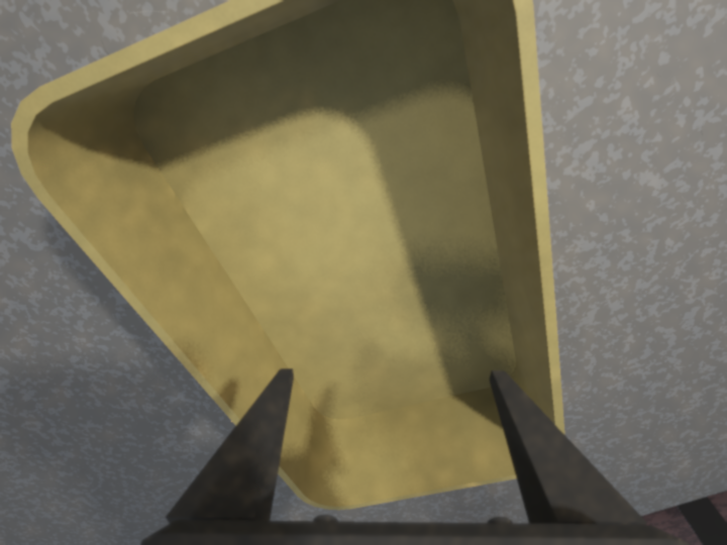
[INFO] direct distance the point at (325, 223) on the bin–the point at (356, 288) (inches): 2
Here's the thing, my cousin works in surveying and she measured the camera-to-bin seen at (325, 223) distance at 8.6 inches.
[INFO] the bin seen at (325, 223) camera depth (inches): 8.6
